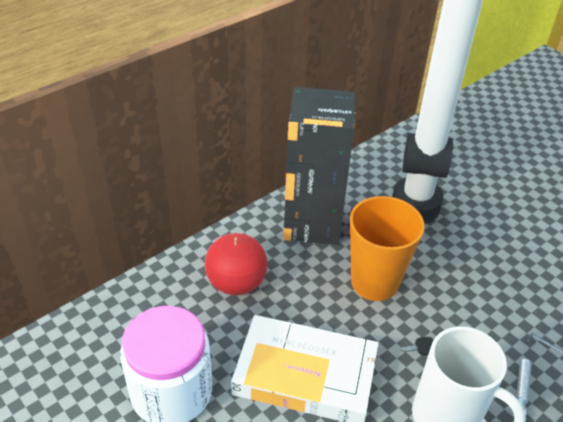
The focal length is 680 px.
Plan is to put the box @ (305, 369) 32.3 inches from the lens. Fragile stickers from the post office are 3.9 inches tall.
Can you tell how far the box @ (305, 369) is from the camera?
About 28.9 inches.
